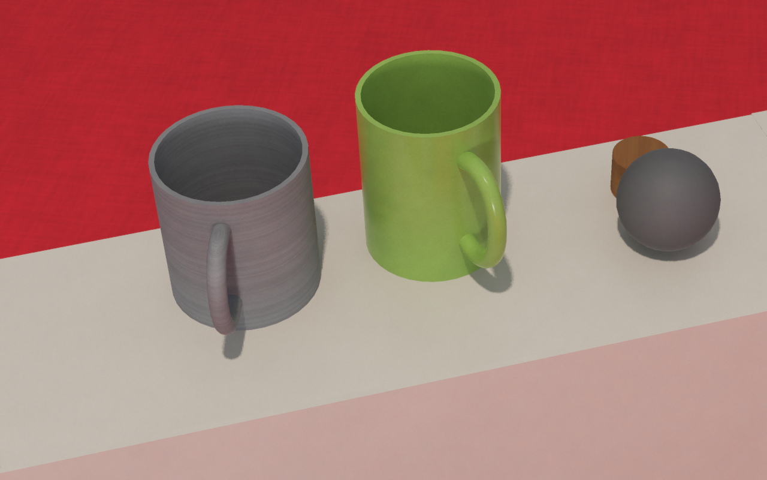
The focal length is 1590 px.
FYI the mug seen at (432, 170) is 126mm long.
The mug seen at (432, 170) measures 75mm across.
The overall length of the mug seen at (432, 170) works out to 126mm.
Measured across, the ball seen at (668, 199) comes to 56mm.
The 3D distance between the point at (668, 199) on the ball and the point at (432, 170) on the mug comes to 129mm.
